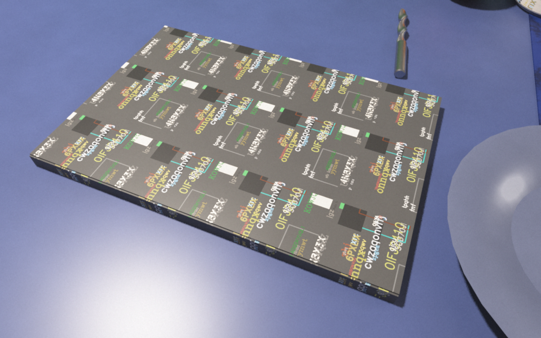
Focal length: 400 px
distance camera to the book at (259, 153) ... 25 centimetres.
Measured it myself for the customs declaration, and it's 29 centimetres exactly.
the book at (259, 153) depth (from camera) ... 29 centimetres.
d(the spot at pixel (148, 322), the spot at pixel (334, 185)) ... 14 centimetres.
